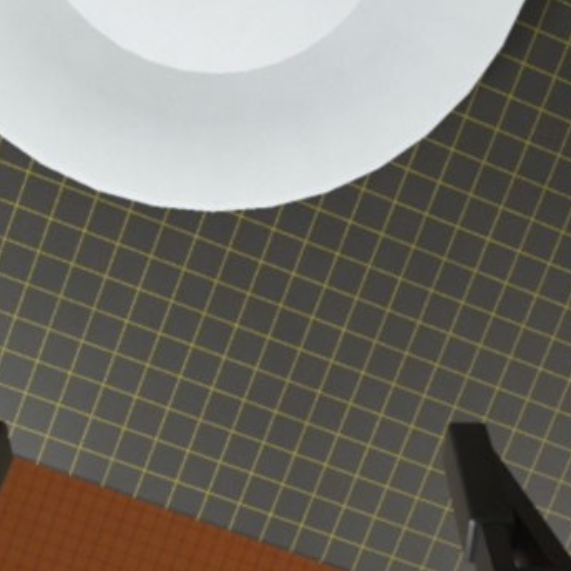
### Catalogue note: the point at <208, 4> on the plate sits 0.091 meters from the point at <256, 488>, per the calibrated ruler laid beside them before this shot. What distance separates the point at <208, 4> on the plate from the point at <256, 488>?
I'll go with the given 0.091 meters.

